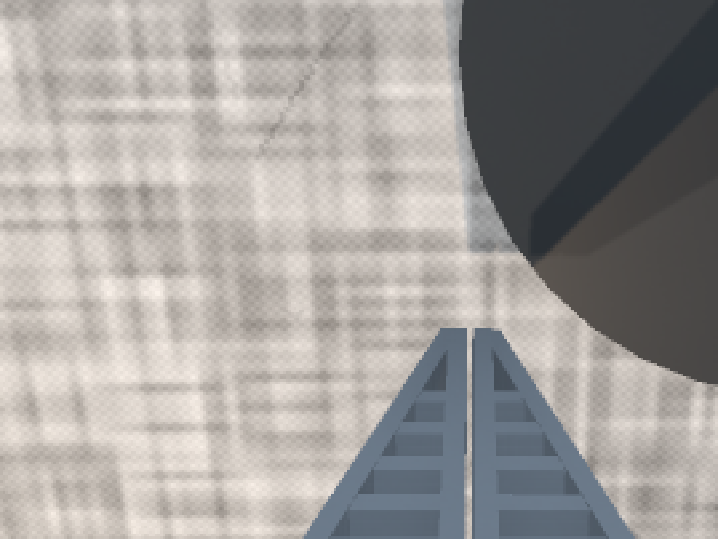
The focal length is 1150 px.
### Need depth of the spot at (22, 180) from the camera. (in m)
0.144

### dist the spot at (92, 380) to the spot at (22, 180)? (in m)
0.028

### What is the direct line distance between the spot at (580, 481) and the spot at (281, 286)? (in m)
0.057

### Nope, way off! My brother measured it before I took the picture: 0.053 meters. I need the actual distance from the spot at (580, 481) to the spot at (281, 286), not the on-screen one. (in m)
0.053

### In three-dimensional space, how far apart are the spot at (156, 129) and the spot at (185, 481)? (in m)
0.047

